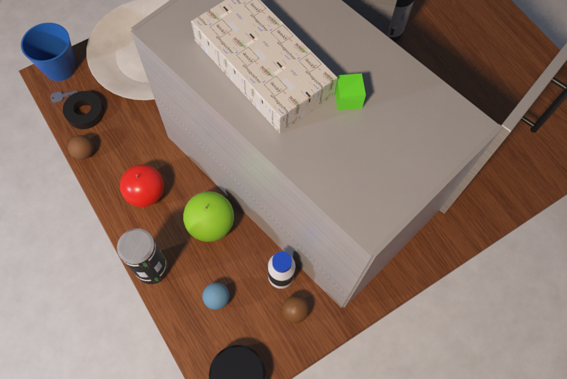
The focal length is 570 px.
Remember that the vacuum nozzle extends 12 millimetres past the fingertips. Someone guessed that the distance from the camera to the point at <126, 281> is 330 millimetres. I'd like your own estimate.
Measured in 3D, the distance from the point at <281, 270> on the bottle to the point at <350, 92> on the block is 298 millimetres.
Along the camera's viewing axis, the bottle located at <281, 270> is 846 millimetres out.
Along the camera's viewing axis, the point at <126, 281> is 1688 millimetres out.
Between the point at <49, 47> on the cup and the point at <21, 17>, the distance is 1166 millimetres.
